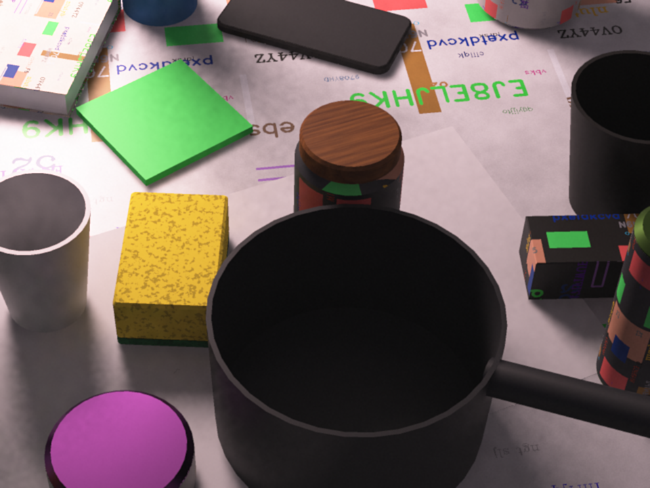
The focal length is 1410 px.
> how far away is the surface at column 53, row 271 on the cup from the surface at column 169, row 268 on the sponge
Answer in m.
Estimated: 0.076 metres.
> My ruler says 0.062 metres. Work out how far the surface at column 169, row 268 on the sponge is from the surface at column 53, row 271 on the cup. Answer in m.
It comes to 0.062 metres.
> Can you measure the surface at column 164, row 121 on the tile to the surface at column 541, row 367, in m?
It comes to 0.272 metres.
